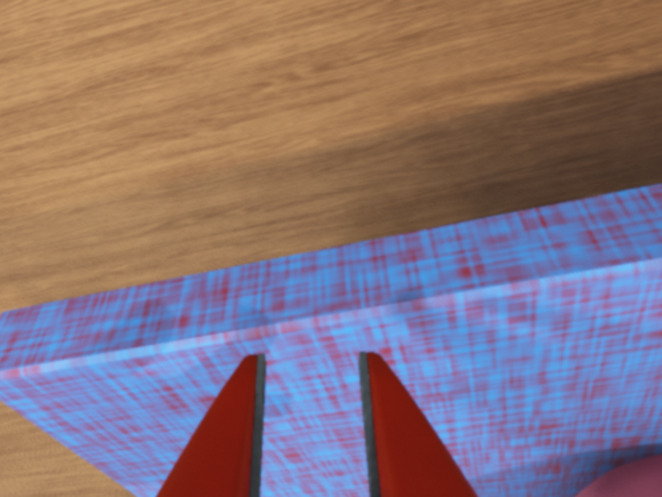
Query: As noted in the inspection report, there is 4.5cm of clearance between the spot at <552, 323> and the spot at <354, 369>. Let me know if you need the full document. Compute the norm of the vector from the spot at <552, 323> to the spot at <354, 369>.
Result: 4.5cm.
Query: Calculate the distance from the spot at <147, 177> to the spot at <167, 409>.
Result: 60.4cm.
